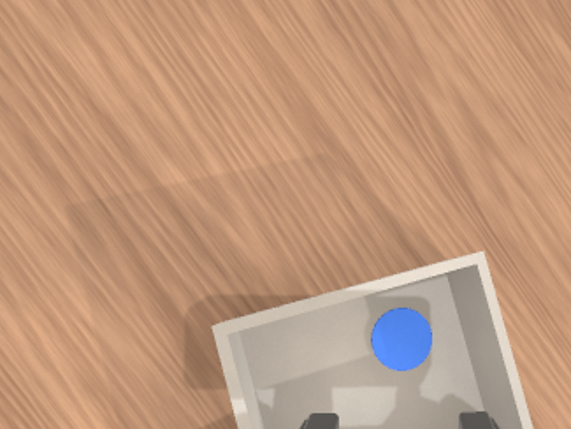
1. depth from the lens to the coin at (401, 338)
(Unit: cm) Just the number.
18
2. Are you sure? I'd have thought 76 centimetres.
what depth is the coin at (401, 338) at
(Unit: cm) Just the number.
18
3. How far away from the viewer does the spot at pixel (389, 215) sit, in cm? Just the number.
20
